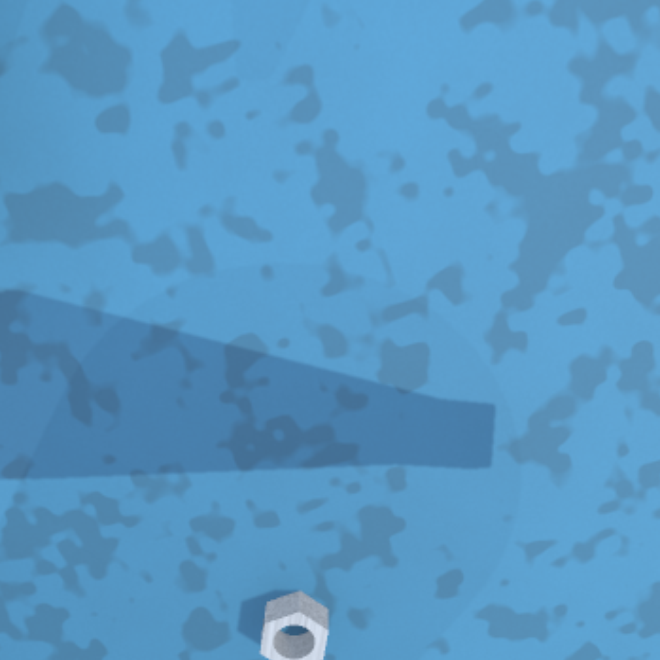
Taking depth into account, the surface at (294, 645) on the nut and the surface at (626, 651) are 7.2 centimeters apart.
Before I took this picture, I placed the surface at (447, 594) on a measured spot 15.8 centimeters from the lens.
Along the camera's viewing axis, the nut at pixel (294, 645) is 15.8 centimeters out.
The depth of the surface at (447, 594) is 15.8 centimeters.
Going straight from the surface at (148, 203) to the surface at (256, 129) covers 2.3 centimeters.
